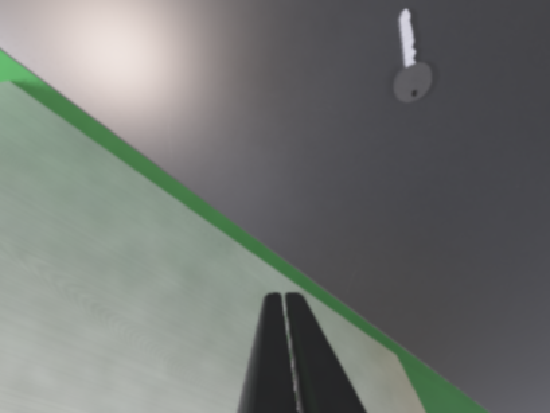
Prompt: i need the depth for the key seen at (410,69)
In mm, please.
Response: Depth: 184 millimetres.

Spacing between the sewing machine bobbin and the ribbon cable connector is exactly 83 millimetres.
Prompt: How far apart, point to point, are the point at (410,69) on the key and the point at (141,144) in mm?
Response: I'd say 175 millimetres.

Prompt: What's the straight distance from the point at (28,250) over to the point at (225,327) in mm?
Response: I'd say 416 millimetres.

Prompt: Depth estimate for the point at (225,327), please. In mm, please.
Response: The point at (225,327) sits about 650 millimetres away.

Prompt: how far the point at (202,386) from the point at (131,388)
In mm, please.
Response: Approximately 138 millimetres.

